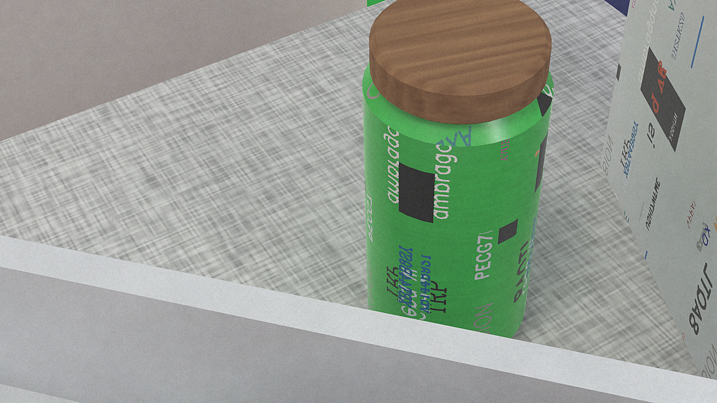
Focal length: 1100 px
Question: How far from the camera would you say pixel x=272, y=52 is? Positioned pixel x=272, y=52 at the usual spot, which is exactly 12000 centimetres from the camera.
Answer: Roughly 56.1 centimetres. The 12000 centimetres figure must have the wrong number or unit.

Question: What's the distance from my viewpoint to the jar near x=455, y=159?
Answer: about 33.9 centimetres

